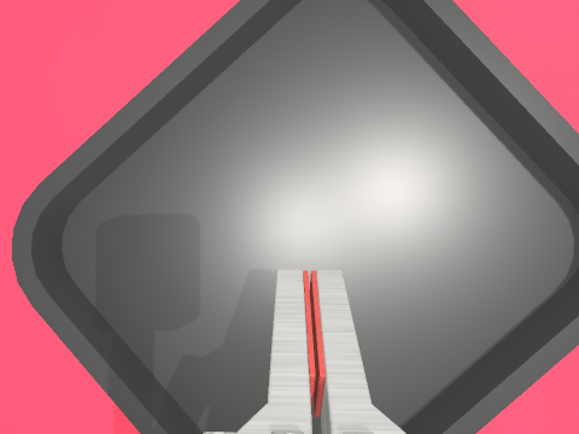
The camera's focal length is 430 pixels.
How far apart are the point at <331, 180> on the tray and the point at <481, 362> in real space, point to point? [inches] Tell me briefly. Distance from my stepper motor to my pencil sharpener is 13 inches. Just about 3.8 inches.
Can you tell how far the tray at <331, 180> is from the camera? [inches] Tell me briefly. That's 7.1 inches.
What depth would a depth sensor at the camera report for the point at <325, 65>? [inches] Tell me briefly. Its depth is about 7.1 inches.
